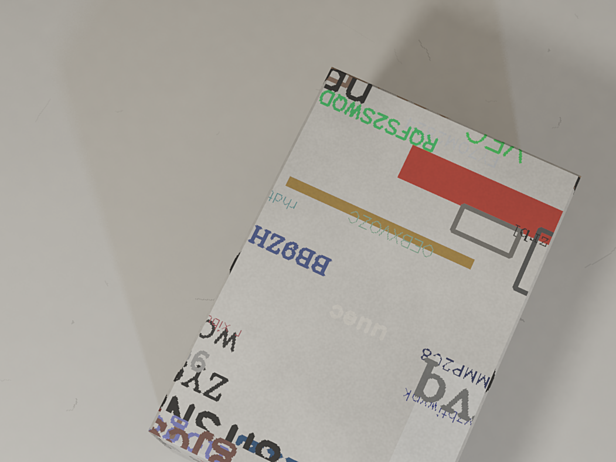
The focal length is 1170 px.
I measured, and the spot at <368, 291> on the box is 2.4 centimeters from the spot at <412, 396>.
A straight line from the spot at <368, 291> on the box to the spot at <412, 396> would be 2.4 centimeters long.
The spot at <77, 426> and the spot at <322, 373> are 8 centimeters apart.
